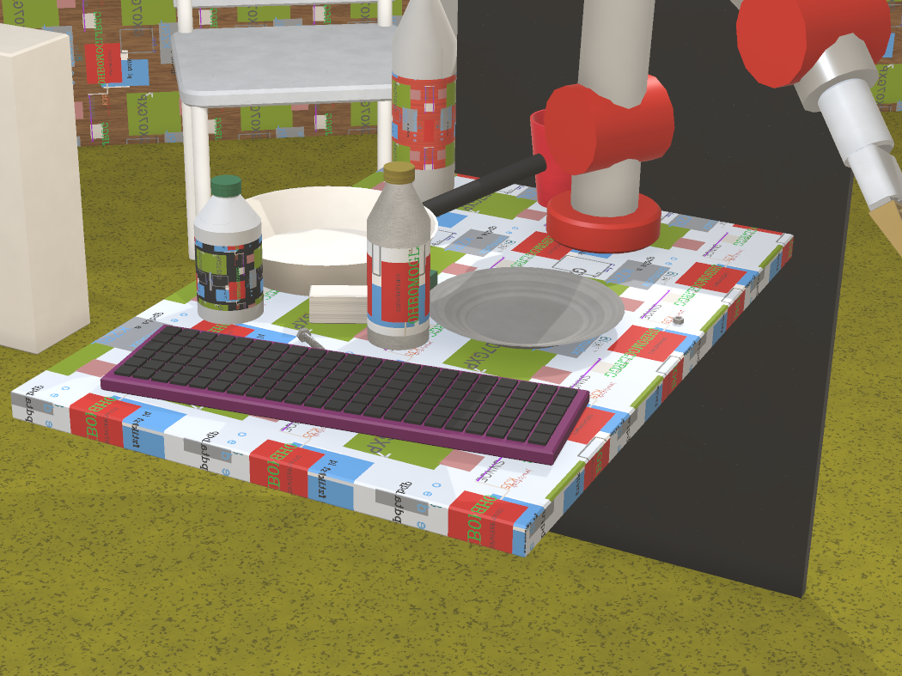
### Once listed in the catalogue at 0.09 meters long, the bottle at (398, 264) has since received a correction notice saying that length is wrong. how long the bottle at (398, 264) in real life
0.19 meters

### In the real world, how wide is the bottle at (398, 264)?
0.06 meters

